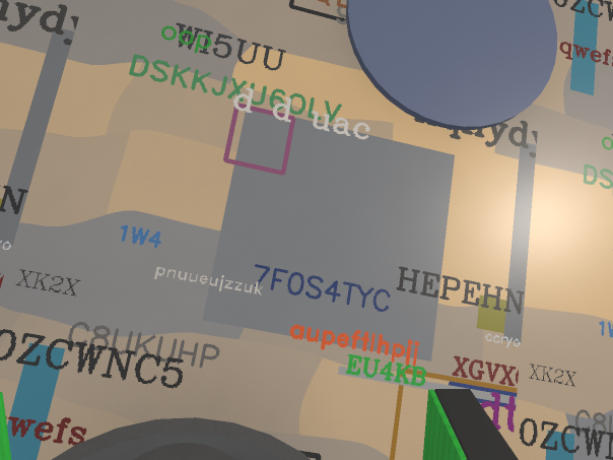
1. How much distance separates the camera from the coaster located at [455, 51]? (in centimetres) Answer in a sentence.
The scene depth at the coaster located at [455, 51] is 25.9 centimetres.
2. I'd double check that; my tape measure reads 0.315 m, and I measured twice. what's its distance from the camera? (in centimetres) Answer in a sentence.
The coaster located at [455, 51] has a depth from the camera of 31.5 centimetres.
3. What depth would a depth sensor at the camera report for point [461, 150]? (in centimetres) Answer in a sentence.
The range from the camera to point [461, 150] is 30.9 centimetres.
